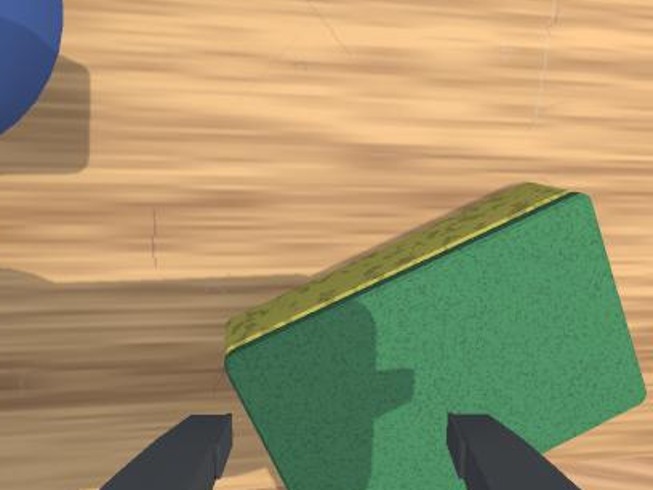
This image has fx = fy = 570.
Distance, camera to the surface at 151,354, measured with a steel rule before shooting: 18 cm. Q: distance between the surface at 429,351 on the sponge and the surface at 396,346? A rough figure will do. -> 1 cm
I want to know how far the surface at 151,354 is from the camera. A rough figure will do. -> 18 cm
